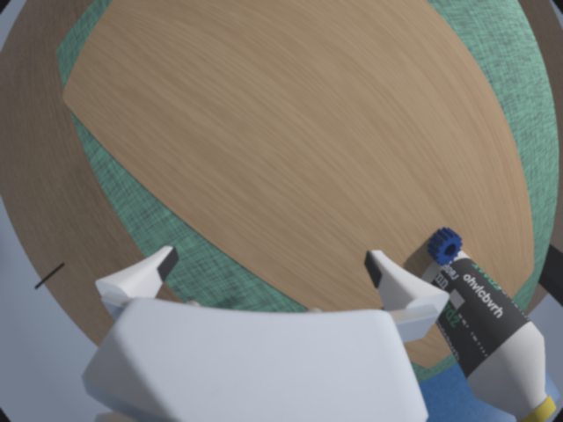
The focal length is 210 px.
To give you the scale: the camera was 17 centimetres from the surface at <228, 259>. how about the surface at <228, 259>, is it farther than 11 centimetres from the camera Yes.
